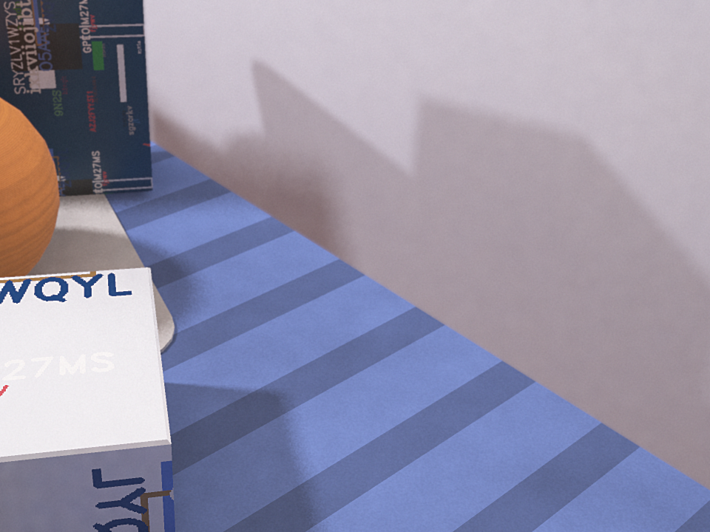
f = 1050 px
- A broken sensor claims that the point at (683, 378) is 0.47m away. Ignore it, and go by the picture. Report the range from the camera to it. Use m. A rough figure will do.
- approx. 0.64m
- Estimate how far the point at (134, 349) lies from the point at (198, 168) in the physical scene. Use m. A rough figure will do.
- approx. 0.74m
